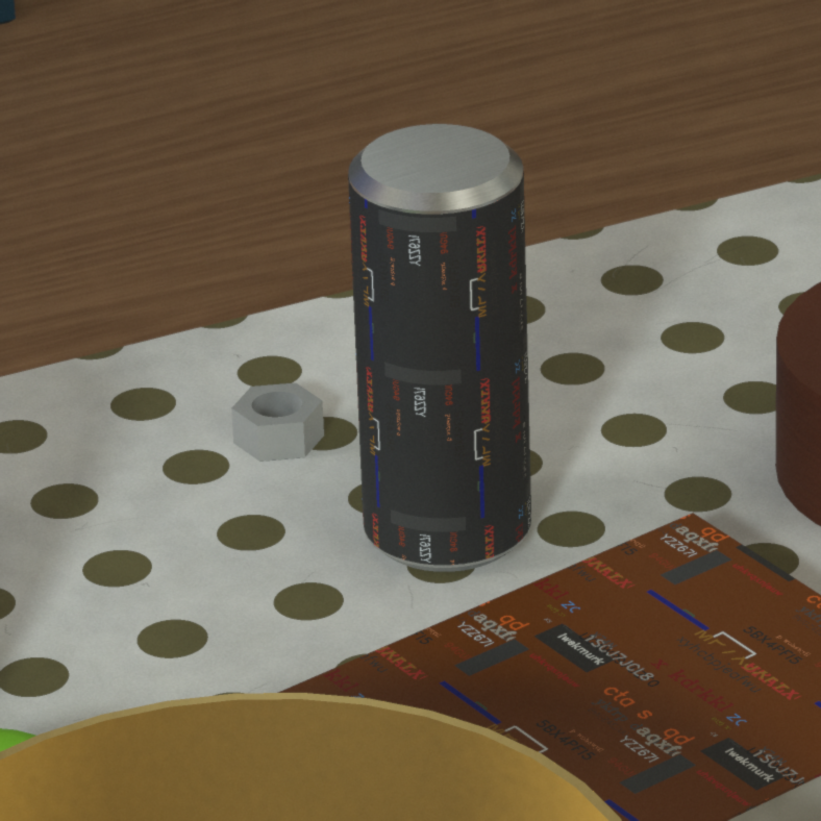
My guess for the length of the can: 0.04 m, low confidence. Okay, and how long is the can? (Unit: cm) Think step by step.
Distance ≈ 150.4 cm
Endpoints: (434, 124), (446, 571)
Apparent size = √((446 - 434)² + (571 - 124)²) = 447 px
Focal length ≈ 4880 px
Real size = distance × apparent size / focal length = 150.4 × 447 / 4880 = 13.8 cm
